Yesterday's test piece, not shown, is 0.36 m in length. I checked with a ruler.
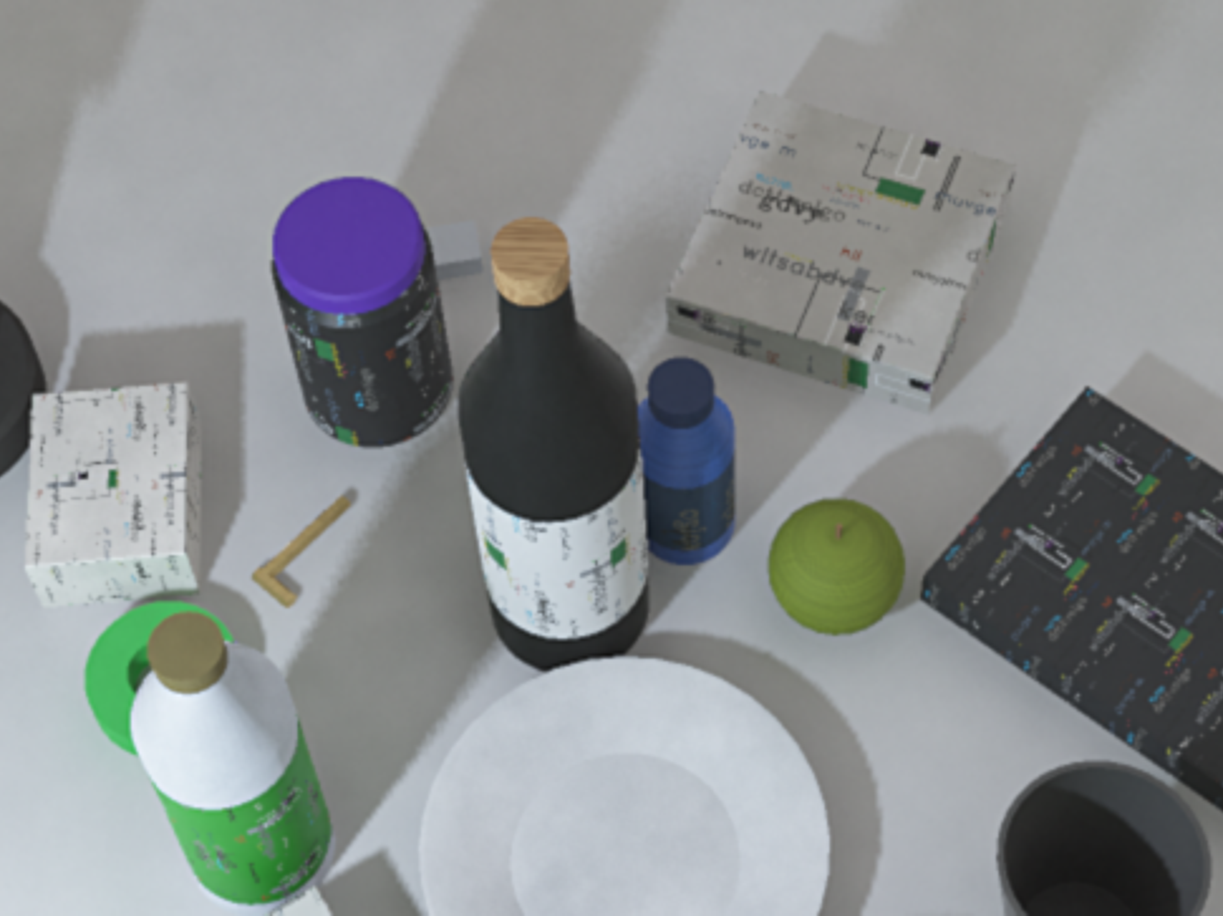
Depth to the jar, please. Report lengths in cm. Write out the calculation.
True size ≈ 7.3 cm
Opposite edges: (288, 330), (440, 292)
Size in the image = √((440 − 288)² + (330 − 292)²) = 157 px
Focal length ≈ 2760 px
Depth = focal length × true size / size in the image = 2760 × 7.3 / 157 = 128.3 cm
